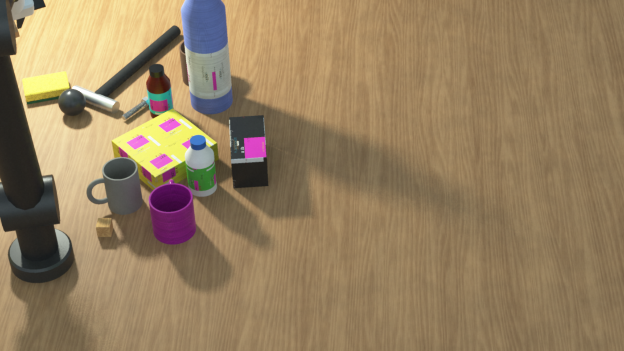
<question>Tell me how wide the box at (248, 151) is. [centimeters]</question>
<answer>7cm.</answer>
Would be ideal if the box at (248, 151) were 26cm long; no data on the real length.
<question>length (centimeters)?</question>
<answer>14cm.</answer>
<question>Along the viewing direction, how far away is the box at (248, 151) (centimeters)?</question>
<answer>232cm.</answer>
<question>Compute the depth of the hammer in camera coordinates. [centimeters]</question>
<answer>260cm.</answer>
